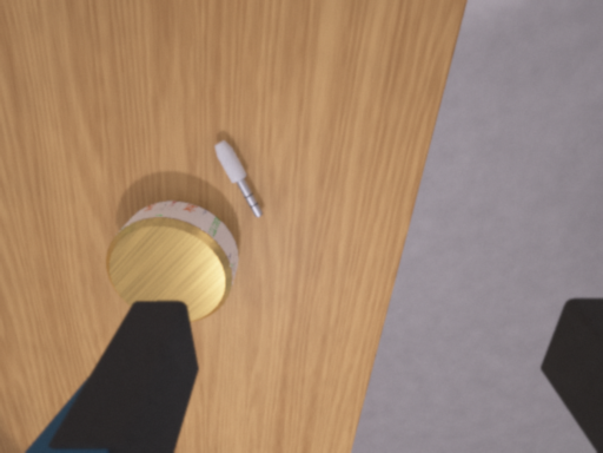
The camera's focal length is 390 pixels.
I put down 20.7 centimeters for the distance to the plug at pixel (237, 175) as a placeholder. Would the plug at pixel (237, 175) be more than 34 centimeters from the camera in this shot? No
